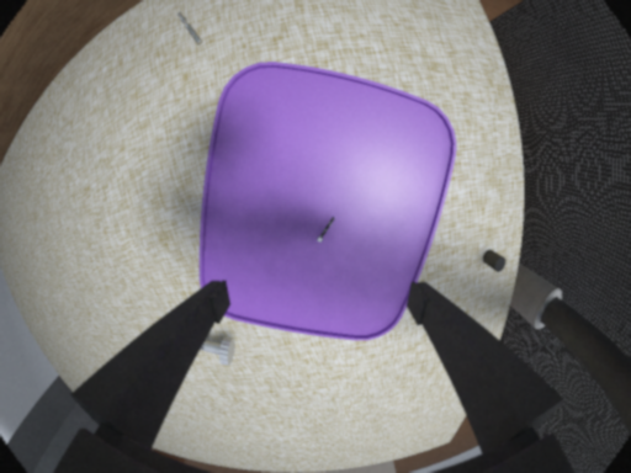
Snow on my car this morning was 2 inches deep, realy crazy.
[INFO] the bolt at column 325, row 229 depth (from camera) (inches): 8.8
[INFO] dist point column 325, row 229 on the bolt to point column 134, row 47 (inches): 13.4
